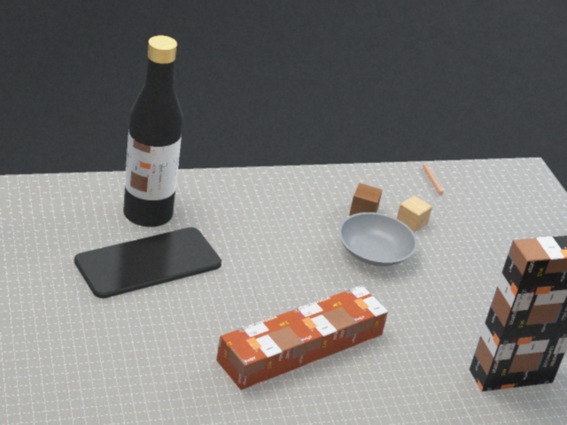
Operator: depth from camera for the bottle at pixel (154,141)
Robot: ~125cm
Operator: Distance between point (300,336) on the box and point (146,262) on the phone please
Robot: ~21cm
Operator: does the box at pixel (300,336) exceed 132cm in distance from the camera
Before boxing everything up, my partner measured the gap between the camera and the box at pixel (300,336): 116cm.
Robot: No
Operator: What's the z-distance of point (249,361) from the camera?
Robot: ~112cm
